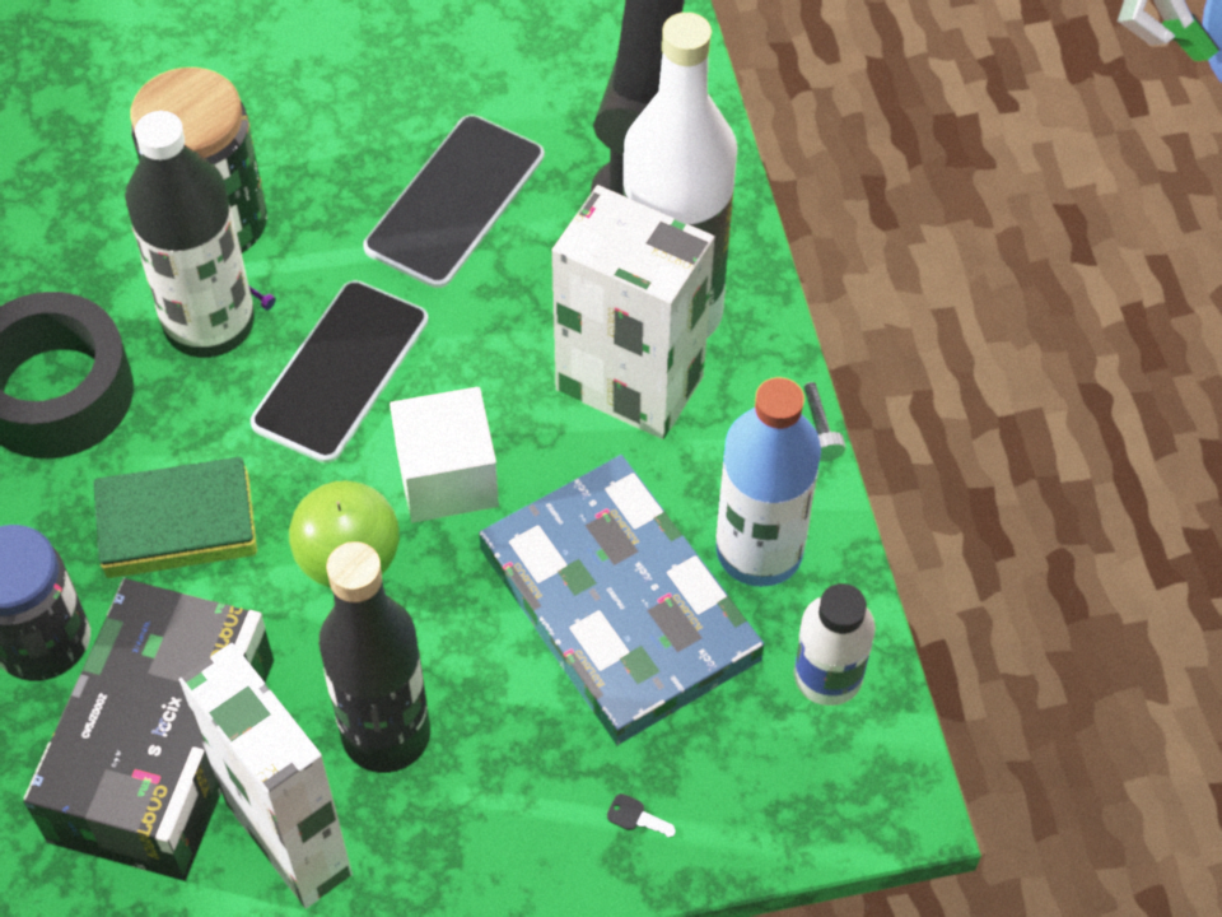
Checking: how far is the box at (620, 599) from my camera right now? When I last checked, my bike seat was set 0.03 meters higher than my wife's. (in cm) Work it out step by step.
Physical size: about 18.0 cm
Edges: (550, 493), (694, 700)
Apparent size = sqrt((694 - 550)^2 + (700 - 493)^2) = 252 px
Focal length: about 2190 px
Depth = focal length * physical size / apparent size = 2190 * 18.0 / 252 = 156.4 cm
